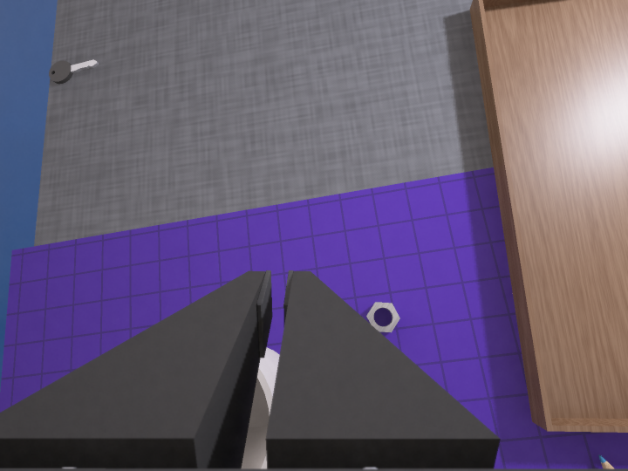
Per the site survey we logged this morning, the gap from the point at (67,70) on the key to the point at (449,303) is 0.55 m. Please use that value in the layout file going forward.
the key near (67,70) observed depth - 0.472 m.
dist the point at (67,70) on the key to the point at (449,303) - 0.55 m.
